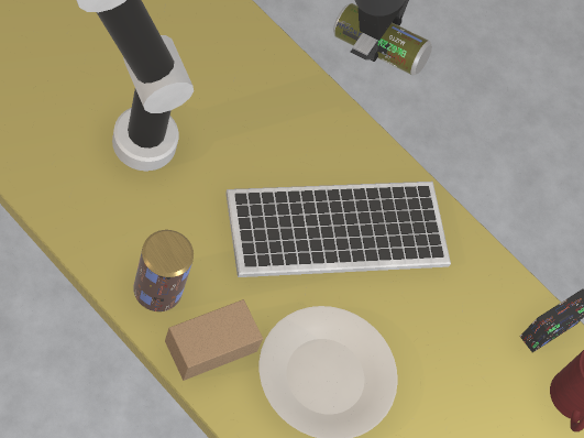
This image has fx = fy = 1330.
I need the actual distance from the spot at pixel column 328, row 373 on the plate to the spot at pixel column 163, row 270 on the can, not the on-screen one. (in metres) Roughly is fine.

0.3 m

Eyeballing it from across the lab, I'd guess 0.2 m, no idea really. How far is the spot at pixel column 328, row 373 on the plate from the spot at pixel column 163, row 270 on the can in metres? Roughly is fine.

0.3 m

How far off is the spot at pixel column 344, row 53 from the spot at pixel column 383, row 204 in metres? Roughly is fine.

1 m

